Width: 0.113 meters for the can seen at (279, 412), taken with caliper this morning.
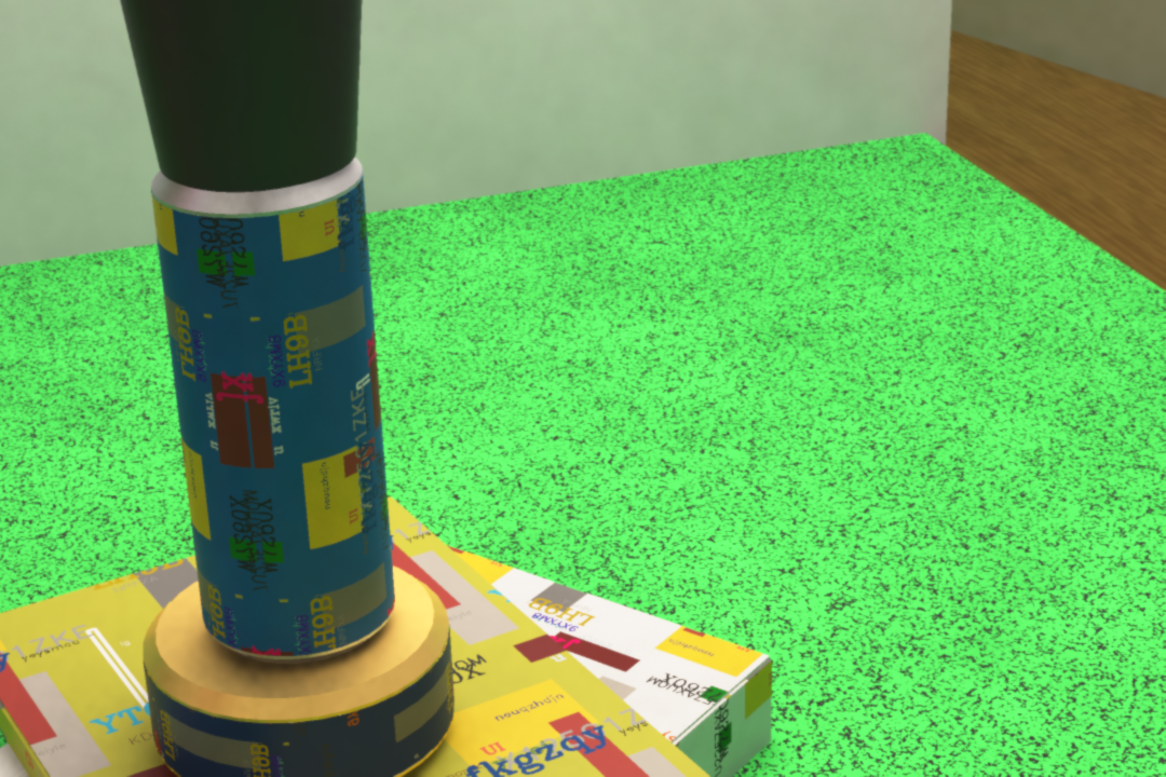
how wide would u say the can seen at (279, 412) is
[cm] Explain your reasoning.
Physical span = 11.3 cm (given)
Answer: 11.3 cm
